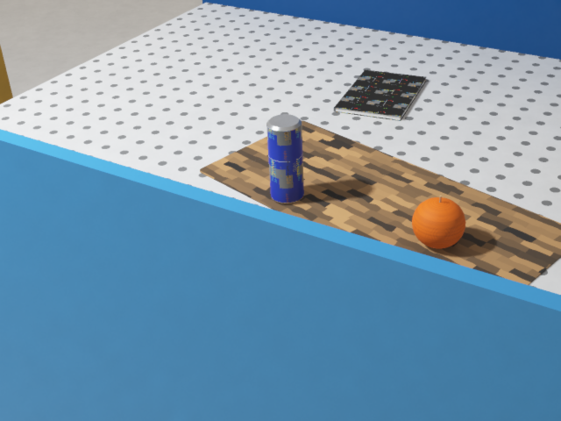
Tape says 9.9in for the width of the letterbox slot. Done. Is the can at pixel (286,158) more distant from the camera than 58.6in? No
